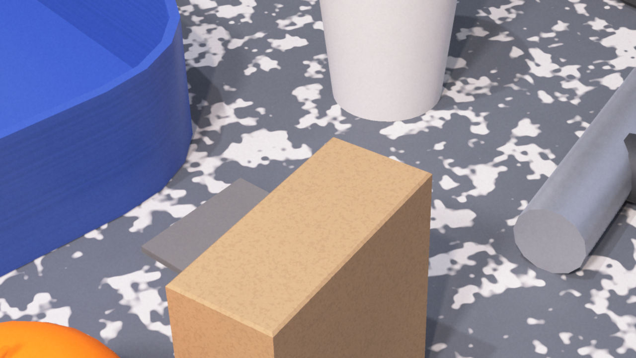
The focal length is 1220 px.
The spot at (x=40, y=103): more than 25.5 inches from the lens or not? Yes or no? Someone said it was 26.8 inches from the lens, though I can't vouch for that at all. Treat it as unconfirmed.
No
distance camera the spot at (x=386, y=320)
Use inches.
13.6
